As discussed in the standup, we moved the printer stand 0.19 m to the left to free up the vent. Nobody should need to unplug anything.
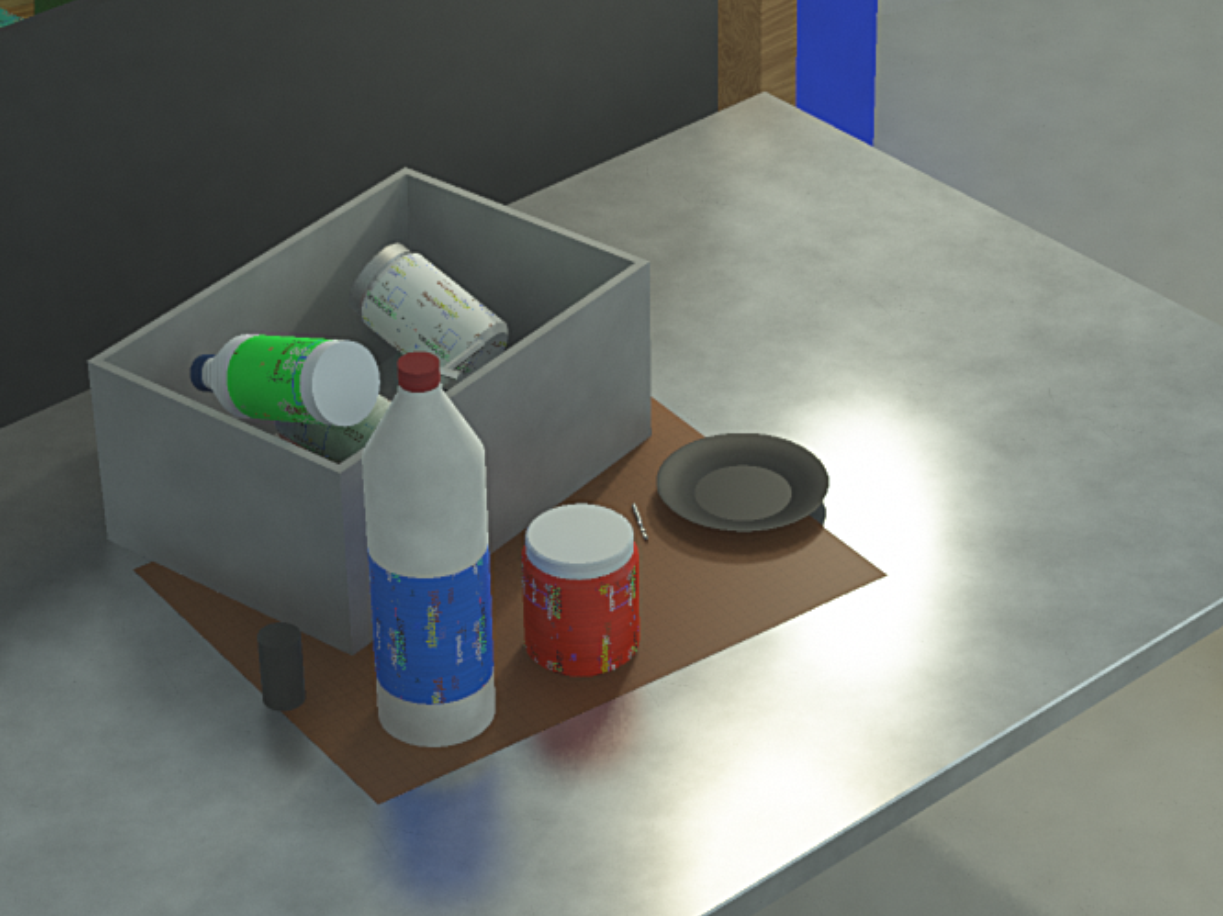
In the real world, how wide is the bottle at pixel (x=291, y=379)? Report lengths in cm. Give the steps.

Depth ≈ 279.0 cm
Edge pixels: (281, 420), (287, 337)
Size in pixels = √((287 - 281)² + (420 - 337)²) = 83 px
Focal length ≈ 3650 px
Physical size = depth · size in pixels / focal length = 279.0 · 83 / 3650 = 6.3 cm
